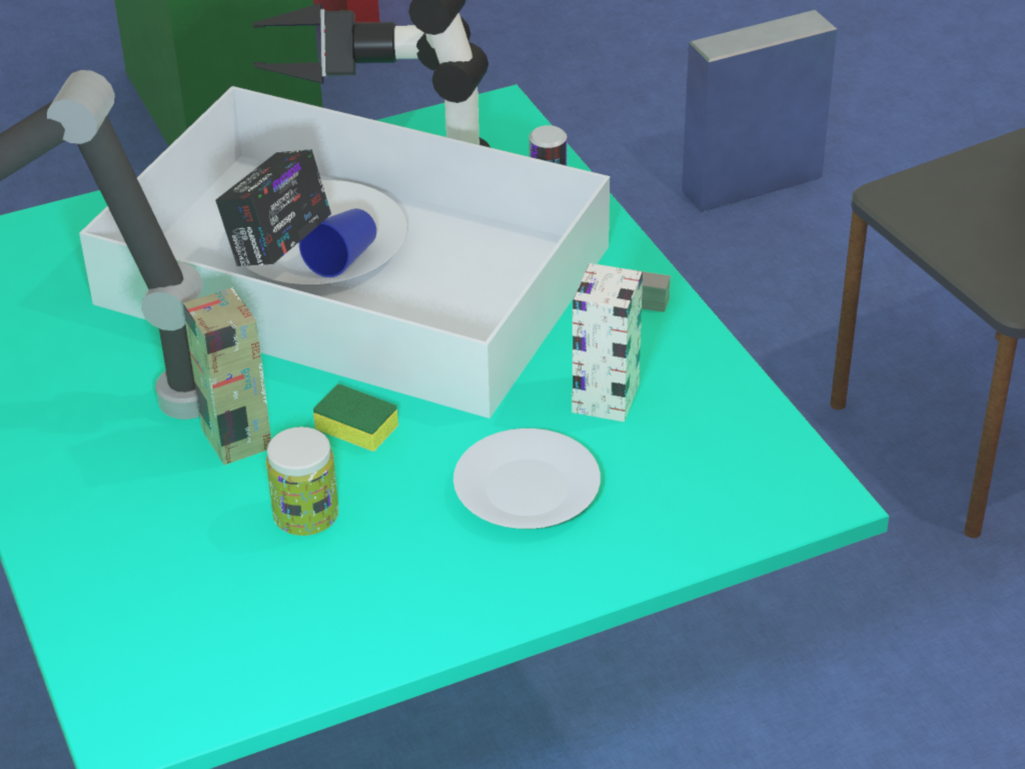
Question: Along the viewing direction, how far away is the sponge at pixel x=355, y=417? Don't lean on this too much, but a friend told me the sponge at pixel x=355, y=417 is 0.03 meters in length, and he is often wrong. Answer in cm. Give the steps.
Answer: Real size ≈ 10.0 cm
Opposite edges: (318, 402), (392, 431)
Size in the image = sqrt((392 - 318)^2 + (431 - 402)^2) = 79 px
Focal length ≈ 2000 px
Distance = focal length * real size / size in the image = 2000 * 10.0 / 79 = 253.2 cm
